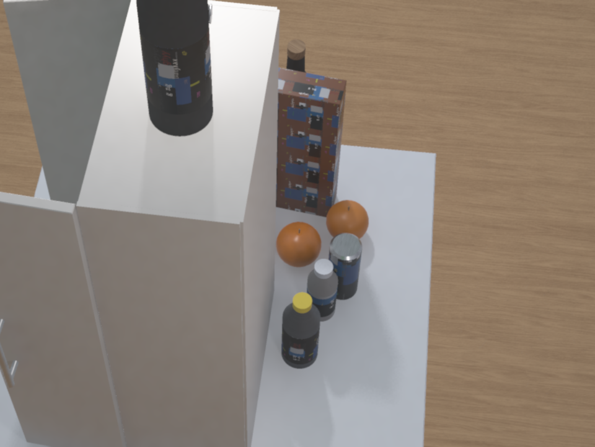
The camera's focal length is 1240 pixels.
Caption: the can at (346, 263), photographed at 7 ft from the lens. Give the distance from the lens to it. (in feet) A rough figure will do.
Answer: 7 ft.
